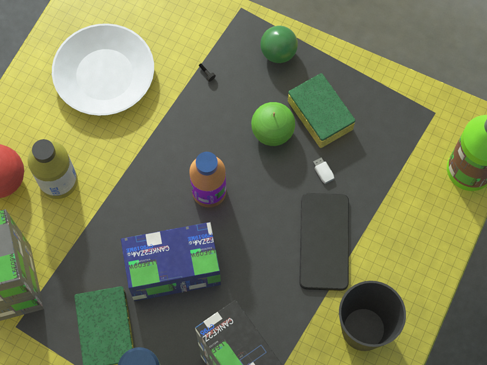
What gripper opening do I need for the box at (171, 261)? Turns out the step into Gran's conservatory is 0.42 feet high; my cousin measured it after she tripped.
0.4 feet.
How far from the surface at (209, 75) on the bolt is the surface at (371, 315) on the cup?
1.4 feet.
